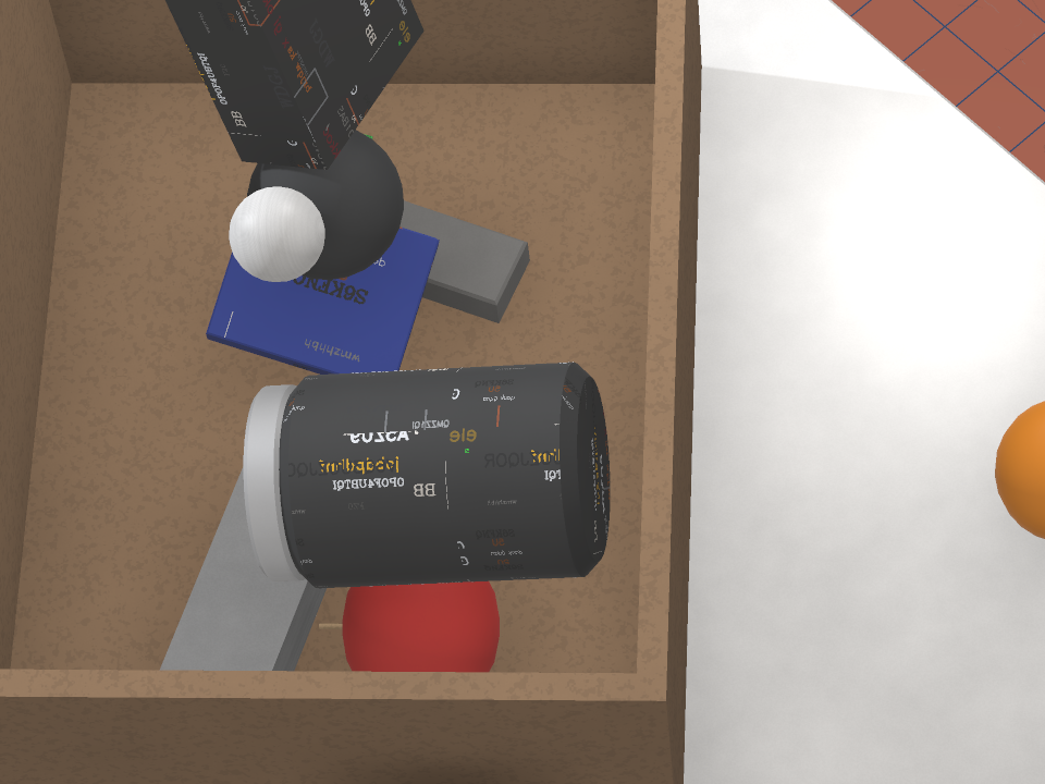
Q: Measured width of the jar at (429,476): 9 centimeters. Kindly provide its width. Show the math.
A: Real size = 9.0 cm, as given
No estimate is needed, so the answer is 9.0 cm.
